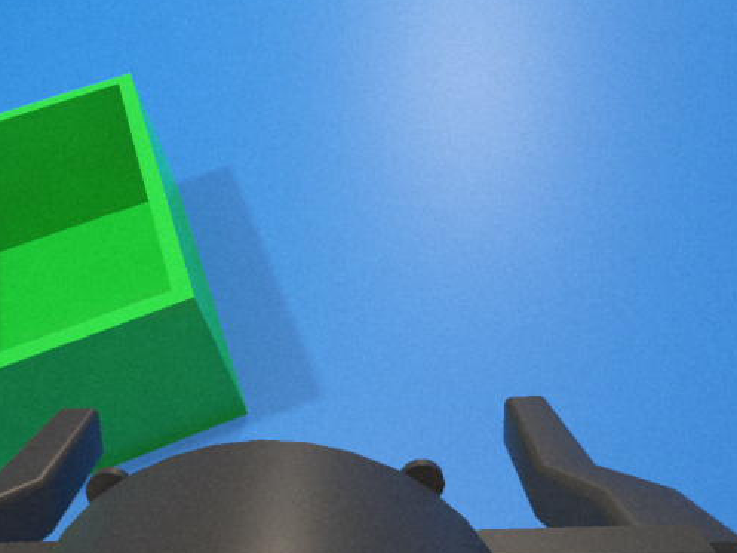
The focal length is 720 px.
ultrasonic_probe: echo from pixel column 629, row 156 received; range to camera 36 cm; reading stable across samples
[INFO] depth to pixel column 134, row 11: 53.5 cm
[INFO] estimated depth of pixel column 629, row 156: 36 cm
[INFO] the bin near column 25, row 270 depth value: 35.3 cm
